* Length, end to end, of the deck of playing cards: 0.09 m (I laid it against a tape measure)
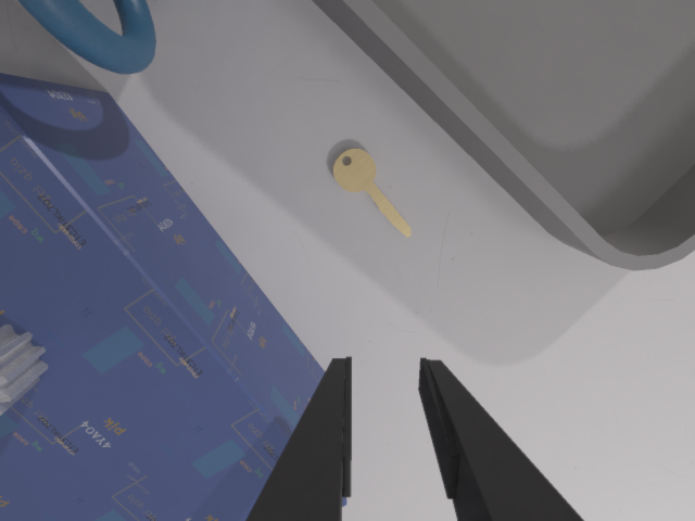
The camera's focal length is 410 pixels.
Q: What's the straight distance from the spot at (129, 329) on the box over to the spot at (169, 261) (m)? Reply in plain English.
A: Somewhere around 0.024 m.
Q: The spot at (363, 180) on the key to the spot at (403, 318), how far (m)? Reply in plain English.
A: About 0.072 m apart.
